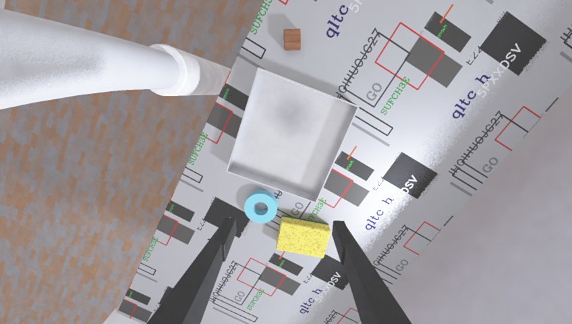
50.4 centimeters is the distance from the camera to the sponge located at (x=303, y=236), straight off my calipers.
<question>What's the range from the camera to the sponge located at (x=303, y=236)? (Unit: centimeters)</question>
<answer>The depth is 50.4 centimeters.</answer>
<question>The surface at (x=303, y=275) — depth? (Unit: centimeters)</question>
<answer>Depth: 57.1 centimeters.</answer>
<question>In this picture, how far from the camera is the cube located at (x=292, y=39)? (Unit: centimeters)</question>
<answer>It's 40 centimeters away.</answer>
